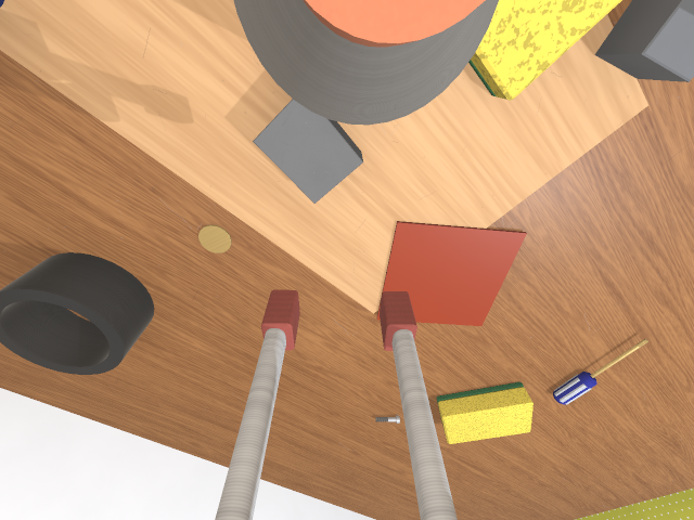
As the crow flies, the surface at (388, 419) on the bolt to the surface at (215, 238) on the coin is 12.3 inches.
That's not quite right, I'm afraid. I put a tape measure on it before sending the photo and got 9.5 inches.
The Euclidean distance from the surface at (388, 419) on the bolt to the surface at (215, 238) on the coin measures 9.5 inches.
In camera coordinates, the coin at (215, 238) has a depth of 7.4 inches.
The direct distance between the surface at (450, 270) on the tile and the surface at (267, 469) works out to 13.6 inches.
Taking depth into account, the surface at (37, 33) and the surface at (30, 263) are 5.6 inches apart.
